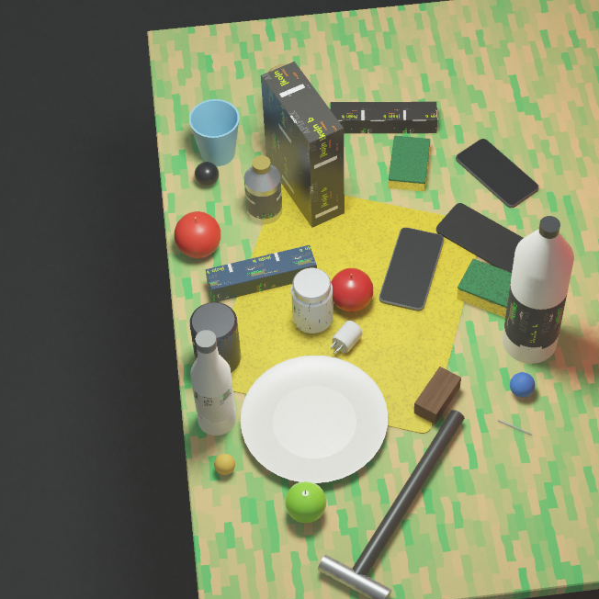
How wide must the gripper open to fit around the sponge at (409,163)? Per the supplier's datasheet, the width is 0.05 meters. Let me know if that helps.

0.05 meters

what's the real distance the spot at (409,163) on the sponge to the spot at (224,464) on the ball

about 0.51 meters

